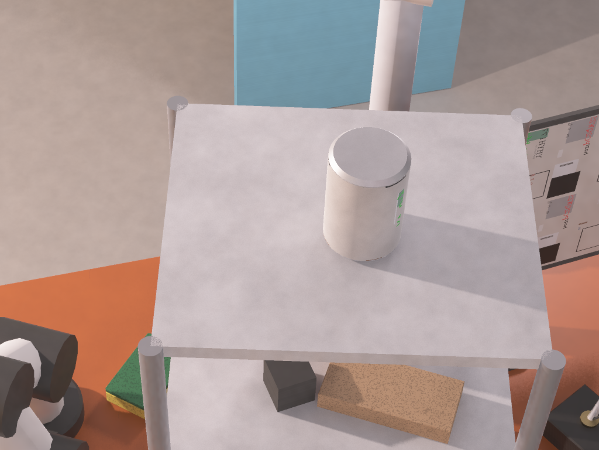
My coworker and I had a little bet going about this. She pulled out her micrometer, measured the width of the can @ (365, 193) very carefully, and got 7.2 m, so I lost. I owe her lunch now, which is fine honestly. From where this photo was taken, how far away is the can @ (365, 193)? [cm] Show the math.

7.2 m can't be right, so I'll go by the picture.
Physical span ≈ 7.2 cm
Opposite edges: (325, 190), (405, 198)
Span in pixels = √((405 − 325)² + (198 − 190)²) = 80 px
Focal length ≈ 1320 px
Depth = focal length × physical span / span in pixels = 1320 × 7.2 / 80 = 118.8 cm
